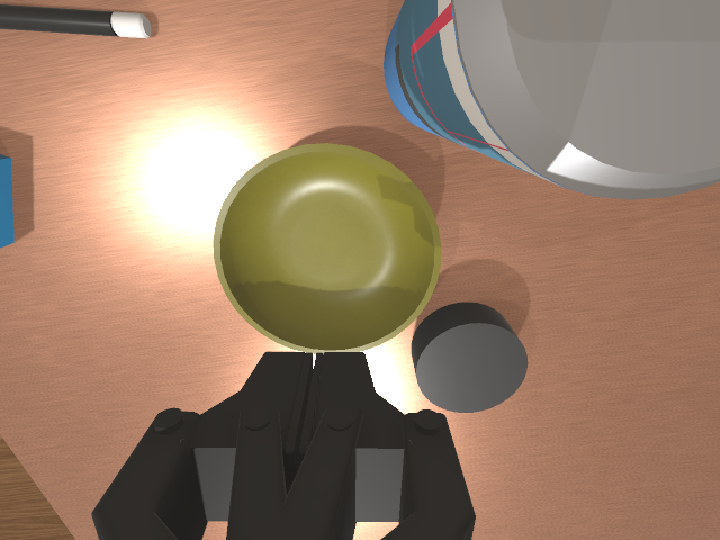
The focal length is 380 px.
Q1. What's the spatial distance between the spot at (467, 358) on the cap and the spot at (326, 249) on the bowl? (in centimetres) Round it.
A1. 9cm.

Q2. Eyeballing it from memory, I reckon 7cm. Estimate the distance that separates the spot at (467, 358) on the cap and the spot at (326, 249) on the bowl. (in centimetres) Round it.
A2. 9cm.

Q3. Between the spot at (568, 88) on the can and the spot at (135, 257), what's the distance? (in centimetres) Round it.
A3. 21cm.

